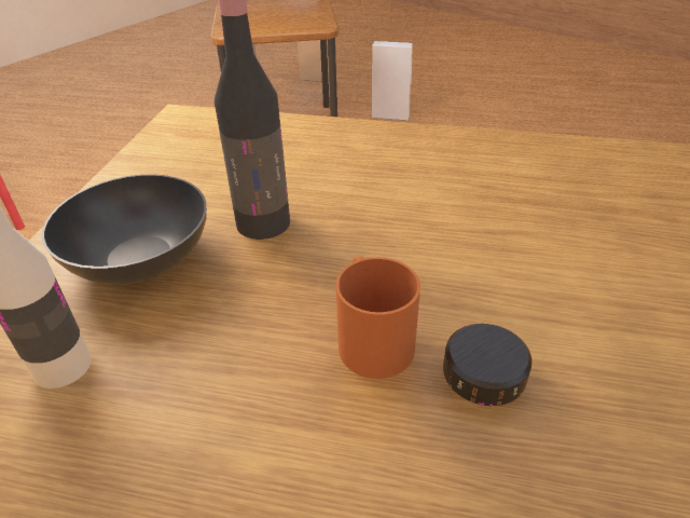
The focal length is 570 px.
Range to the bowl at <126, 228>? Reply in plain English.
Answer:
0.783 meters.
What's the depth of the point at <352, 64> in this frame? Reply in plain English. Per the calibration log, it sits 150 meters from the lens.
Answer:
About 2.915 meters, going by the photo. Is 150 meters a typo?
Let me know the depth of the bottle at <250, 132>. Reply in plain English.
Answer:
The bottle at <250, 132> sits about 0.672 meters away.
